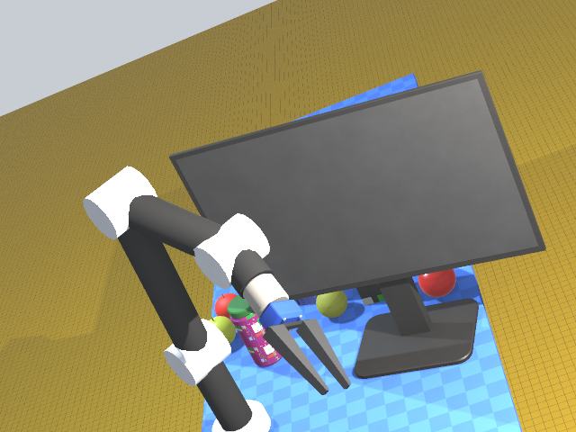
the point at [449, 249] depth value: 1.79 m
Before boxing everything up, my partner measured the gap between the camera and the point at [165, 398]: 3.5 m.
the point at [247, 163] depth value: 1.79 m
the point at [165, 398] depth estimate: 3.5 m
